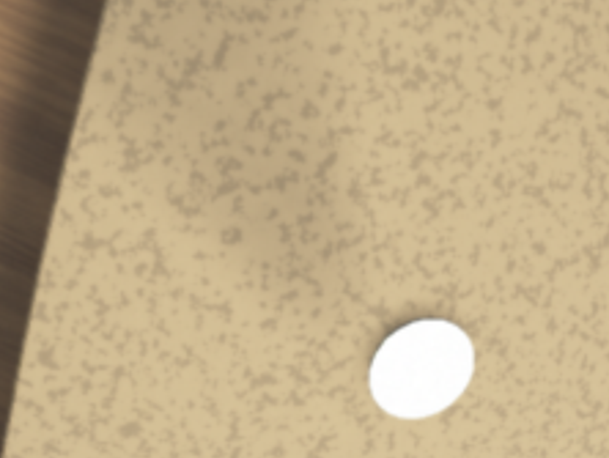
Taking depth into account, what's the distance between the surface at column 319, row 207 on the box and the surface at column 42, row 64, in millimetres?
Approximately 71mm.
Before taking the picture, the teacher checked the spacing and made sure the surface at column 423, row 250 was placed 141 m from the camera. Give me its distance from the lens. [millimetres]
I think there's been a mix-up: it looks like 141mm, not 141 m.
